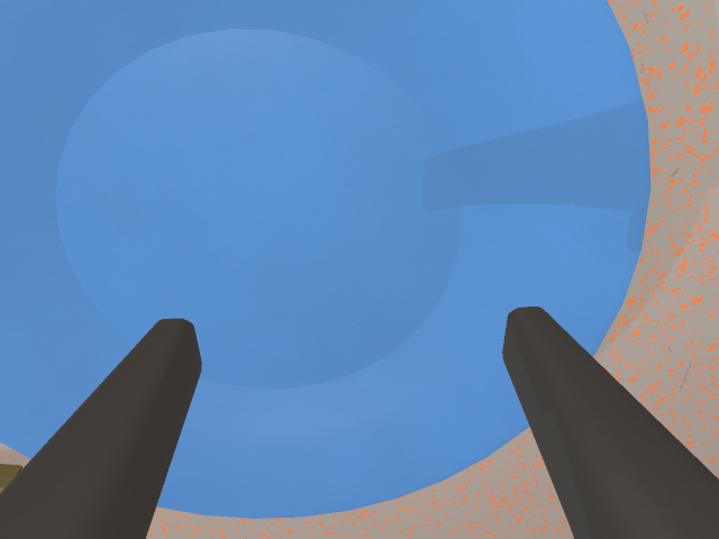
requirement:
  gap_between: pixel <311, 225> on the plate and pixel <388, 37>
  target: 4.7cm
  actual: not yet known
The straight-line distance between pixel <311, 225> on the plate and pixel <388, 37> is 5.6cm.
